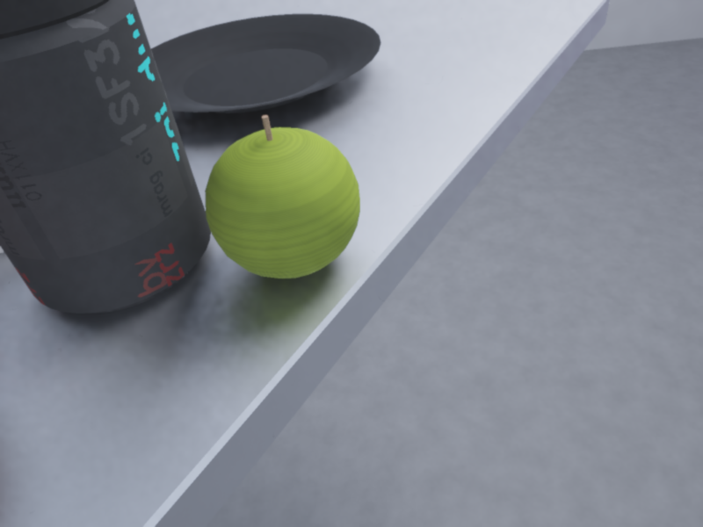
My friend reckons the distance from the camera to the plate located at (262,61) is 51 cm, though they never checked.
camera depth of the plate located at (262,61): 47.1 cm
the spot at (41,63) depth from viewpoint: 17.7 cm
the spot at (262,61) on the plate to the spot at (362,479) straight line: 93 cm
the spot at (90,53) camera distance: 18.6 cm
